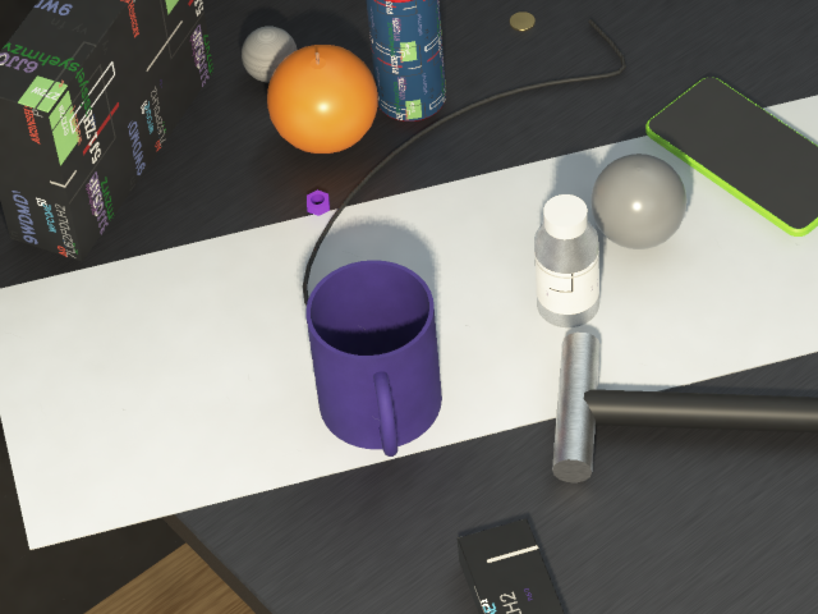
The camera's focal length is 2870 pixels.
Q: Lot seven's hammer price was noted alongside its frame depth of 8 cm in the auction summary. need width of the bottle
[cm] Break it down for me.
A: Distance from the camera ~ 199.5 cm
Edge pixels: (534, 260), (598, 260)
Size in the image = 598 - 534 = 64 px
Physical size = distance from the camera * size in the image / focal length = 199.5 * 64 / 2870 = 4.4 cm
